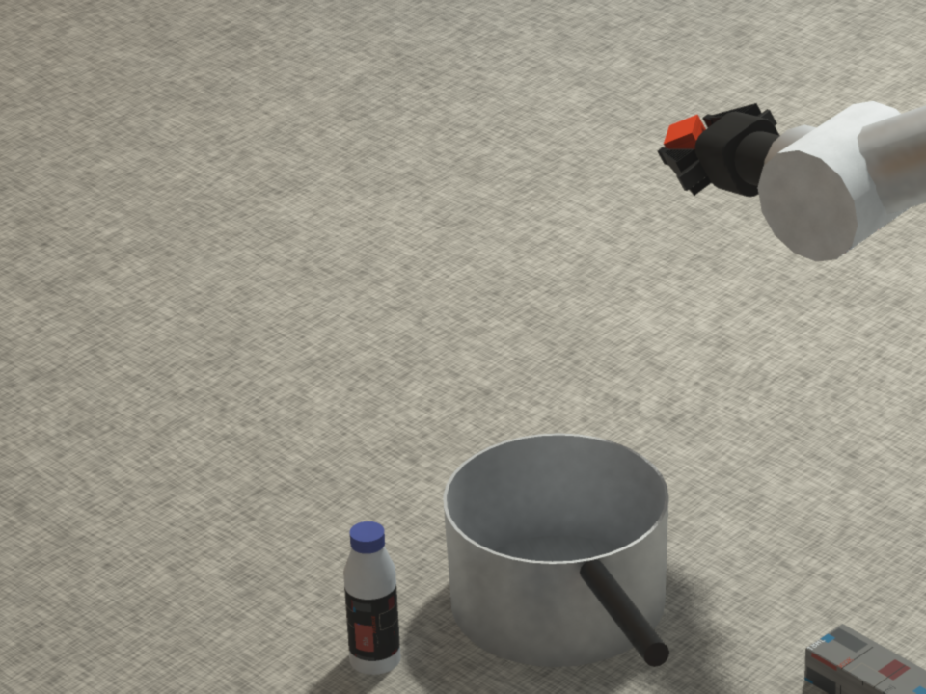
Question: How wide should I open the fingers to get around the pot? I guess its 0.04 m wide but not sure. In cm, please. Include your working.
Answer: Depth ~ 258.7 cm
Endpoints: (448, 551), (667, 549)
Size in pixels = sqrt((667 - 448)**2 + (551 - 549)**2) = 219 px
Focal length ~ 2940 px
Physical size = depth * size in pixels / focal length = 258.7 * 219 / 2940 = 19.3 cm
